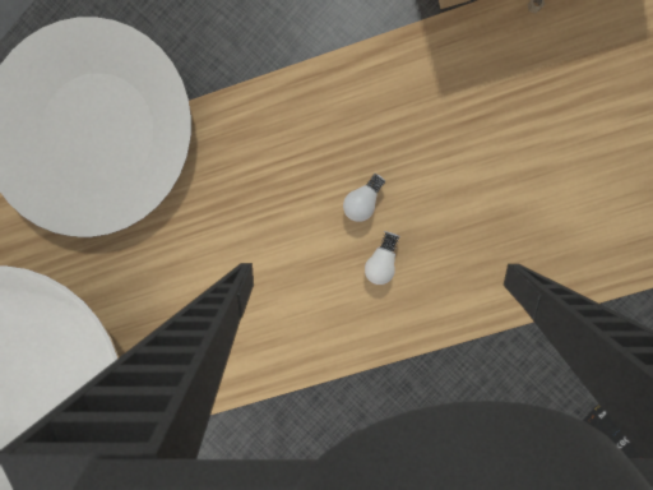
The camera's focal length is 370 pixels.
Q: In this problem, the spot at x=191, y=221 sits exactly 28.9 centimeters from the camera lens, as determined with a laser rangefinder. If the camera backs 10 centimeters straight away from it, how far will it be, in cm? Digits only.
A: 38.9
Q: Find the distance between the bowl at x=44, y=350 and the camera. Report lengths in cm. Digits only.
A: 29.3
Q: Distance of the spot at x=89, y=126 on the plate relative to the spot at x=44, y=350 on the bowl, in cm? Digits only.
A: 18.1
